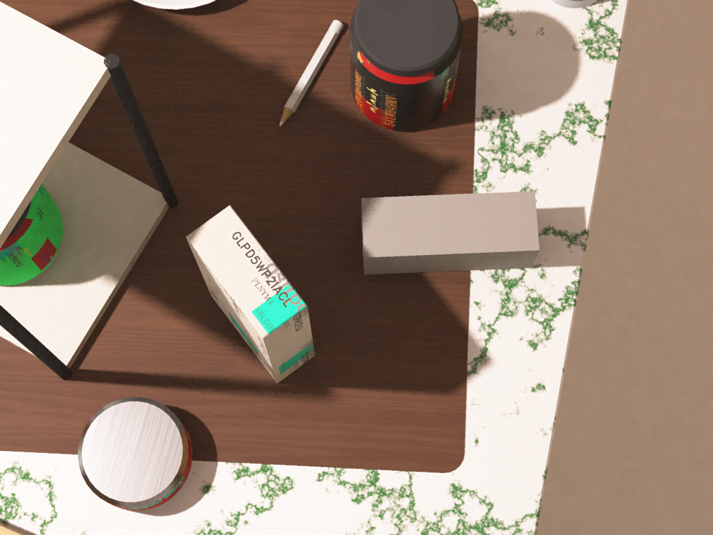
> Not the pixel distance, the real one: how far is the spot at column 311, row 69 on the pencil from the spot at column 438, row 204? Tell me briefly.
About 6.8in, straight-line.
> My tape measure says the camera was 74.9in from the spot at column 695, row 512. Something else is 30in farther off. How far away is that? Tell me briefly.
It works out to 104.9in.
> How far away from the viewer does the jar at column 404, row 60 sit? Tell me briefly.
Depth: 42.5in.
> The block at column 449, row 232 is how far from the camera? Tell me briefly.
The camera is 44.3in from the block at column 449, row 232.
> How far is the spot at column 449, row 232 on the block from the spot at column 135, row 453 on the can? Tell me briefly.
Straight line: 11.6in.
